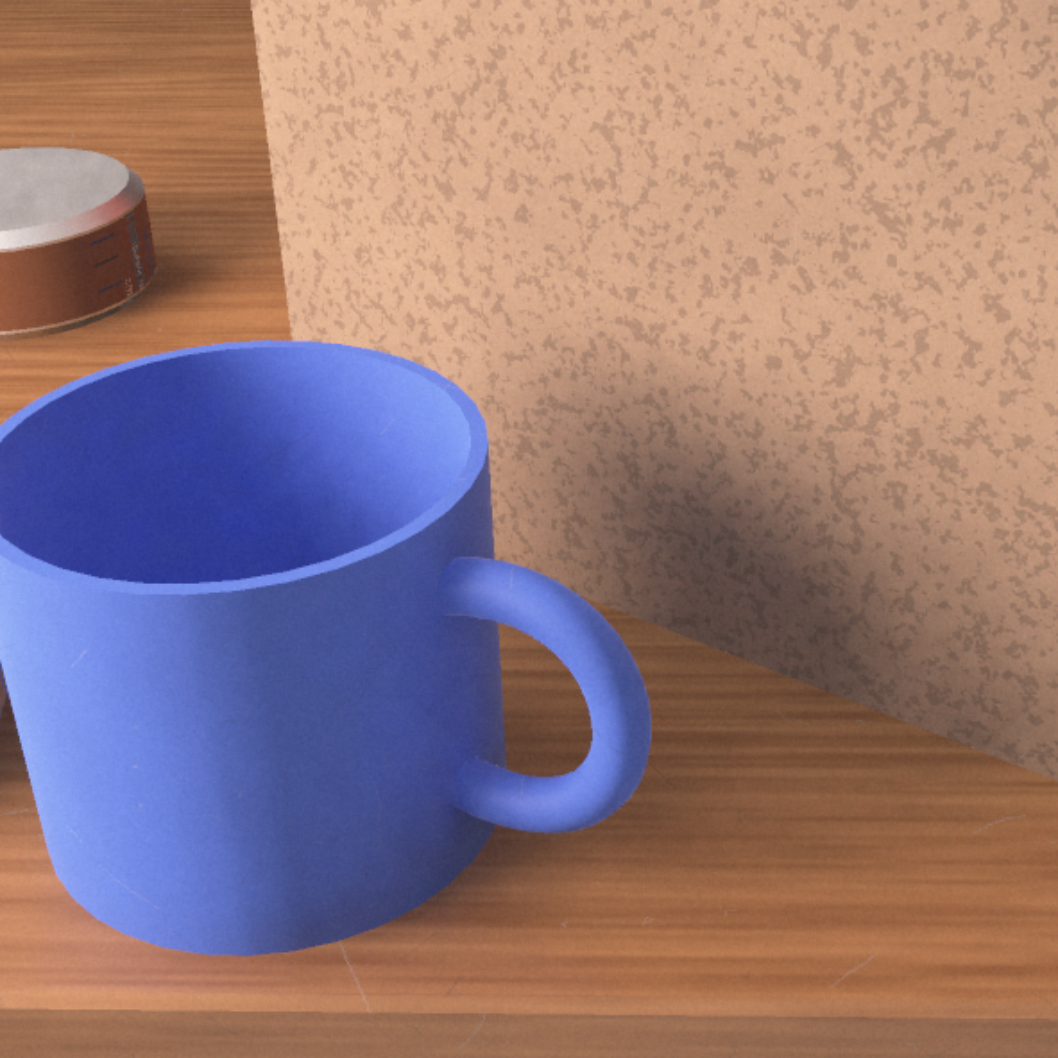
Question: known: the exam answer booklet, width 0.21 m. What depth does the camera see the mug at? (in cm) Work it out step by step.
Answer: Actual span ~ 9.4 cm
Edges: (13, 706), (540, 574)
Span in pixels = sqrt((540 - 13)**2 + (706 - 574)**2) = 543 px
Focal length ~ 1690 px
Depth = focal length * actual span / span in pixels = 1690 * 9.4 / 543 = 29.3 cm
